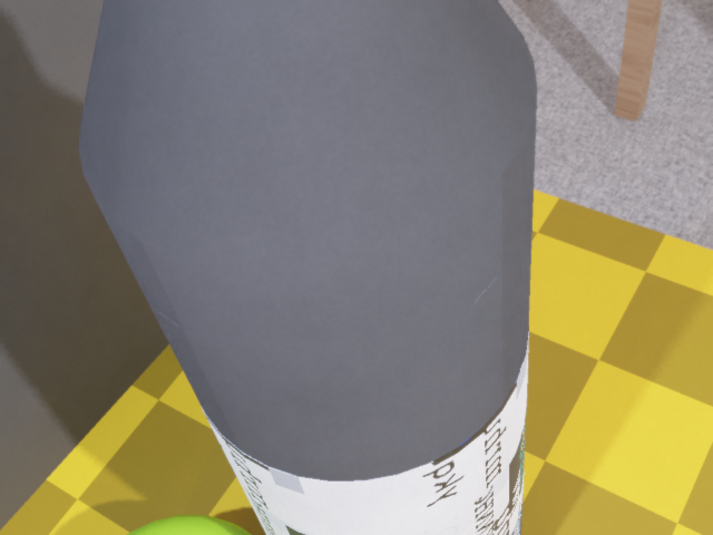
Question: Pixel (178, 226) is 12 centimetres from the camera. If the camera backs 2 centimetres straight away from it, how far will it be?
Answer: 14 centimetres

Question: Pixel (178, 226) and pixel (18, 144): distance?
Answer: 15.1 centimetres

